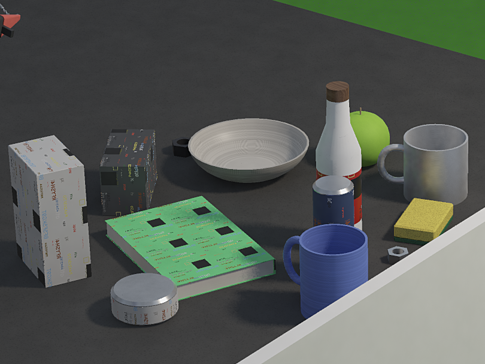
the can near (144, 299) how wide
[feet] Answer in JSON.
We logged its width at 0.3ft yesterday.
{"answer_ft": 0.3}
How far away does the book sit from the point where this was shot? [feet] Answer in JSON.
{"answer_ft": 10.6}
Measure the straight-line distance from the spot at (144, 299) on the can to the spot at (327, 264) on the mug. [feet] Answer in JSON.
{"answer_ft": 0.9}
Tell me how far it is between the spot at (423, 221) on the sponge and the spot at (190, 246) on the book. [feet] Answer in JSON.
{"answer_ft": 1.1}
